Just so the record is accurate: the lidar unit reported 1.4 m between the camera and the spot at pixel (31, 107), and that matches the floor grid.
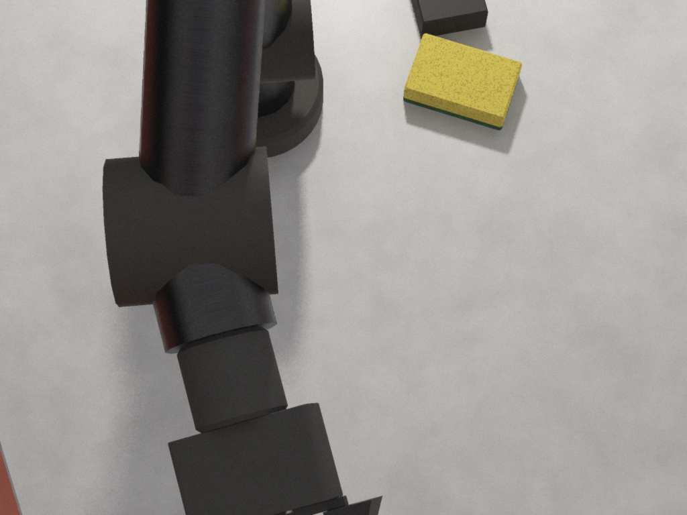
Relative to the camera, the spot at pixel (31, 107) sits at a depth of 1.4 m.
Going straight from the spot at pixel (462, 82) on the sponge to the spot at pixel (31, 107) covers 0.4 m.
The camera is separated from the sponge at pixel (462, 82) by 1.4 m.
